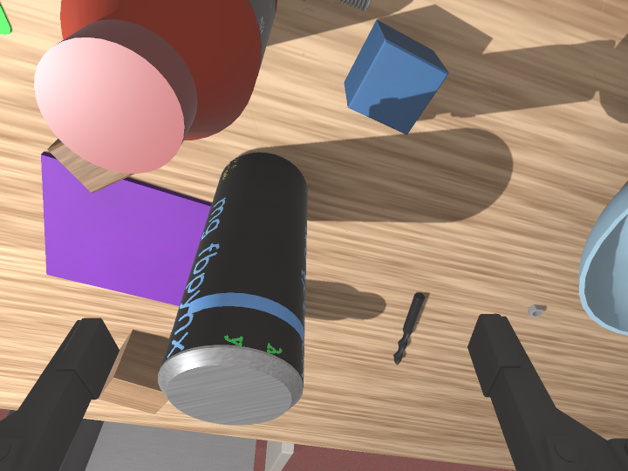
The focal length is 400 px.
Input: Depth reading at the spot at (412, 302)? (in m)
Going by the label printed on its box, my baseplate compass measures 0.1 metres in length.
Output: Approx. 0.313 metres.
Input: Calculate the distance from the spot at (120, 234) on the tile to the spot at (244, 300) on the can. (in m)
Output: Approx. 0.161 metres.
